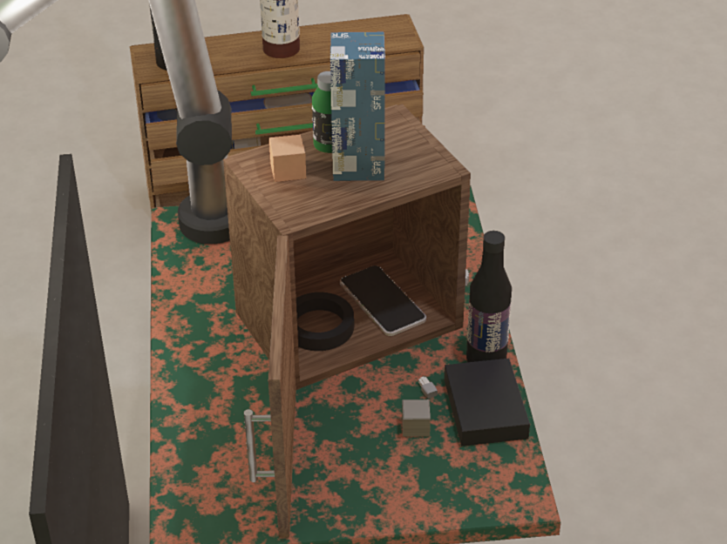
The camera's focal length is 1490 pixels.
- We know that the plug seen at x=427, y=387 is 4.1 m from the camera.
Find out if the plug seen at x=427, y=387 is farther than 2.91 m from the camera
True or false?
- true
